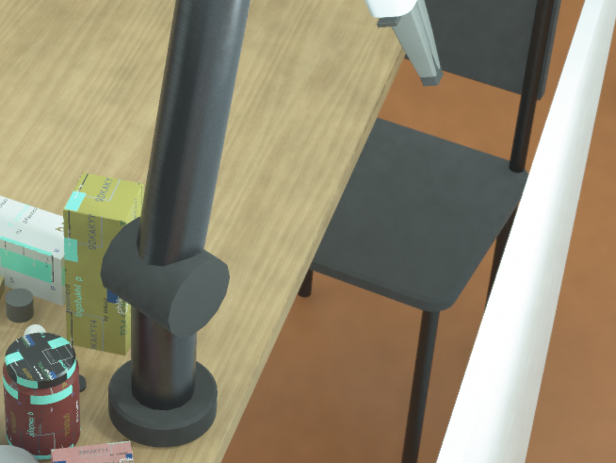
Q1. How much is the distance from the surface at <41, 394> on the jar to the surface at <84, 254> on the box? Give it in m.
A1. 0.18 m

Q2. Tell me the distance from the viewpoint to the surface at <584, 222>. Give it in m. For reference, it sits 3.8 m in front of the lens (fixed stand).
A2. 3.8 m

